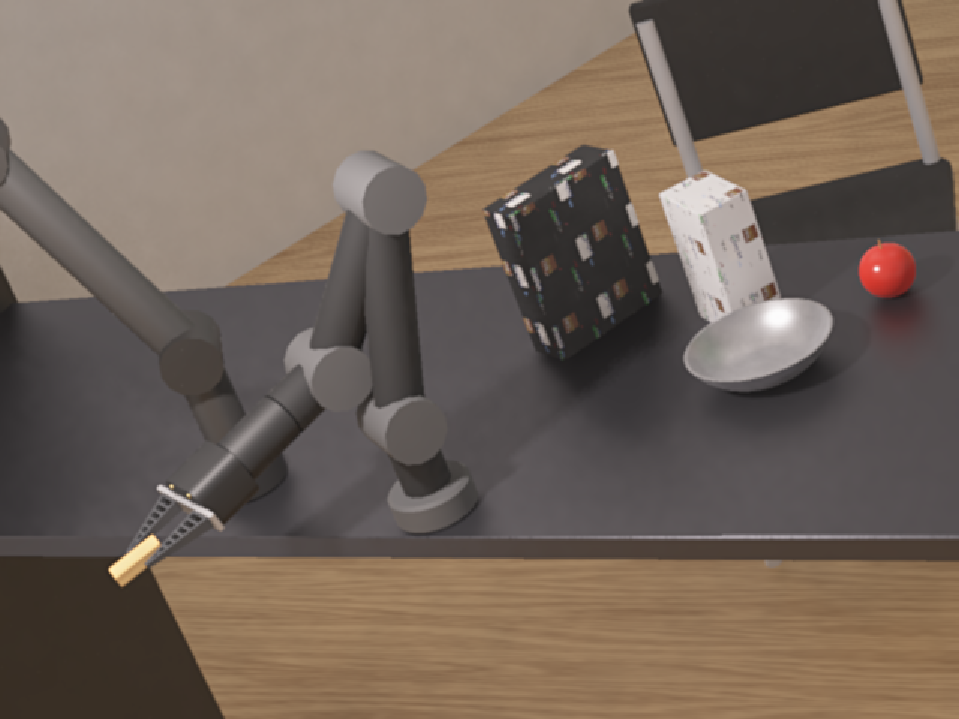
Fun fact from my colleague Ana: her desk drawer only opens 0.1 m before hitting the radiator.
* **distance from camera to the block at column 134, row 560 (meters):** 2.3
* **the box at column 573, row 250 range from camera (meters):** 2.7
